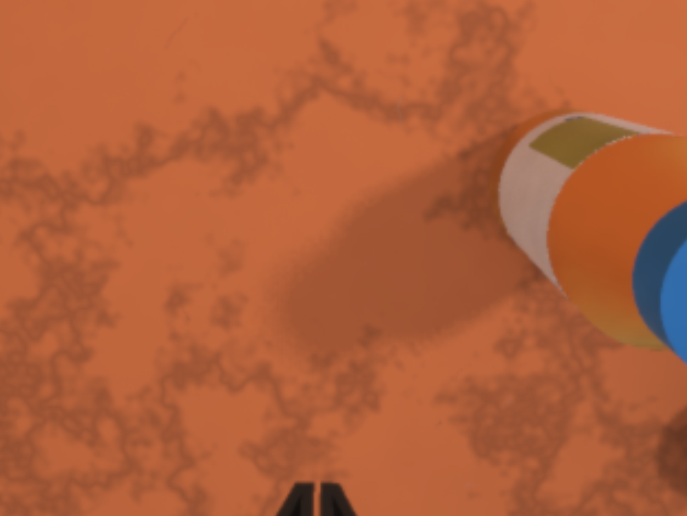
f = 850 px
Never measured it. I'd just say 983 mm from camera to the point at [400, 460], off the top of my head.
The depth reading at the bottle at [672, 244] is 140 mm.
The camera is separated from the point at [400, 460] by 270 mm.
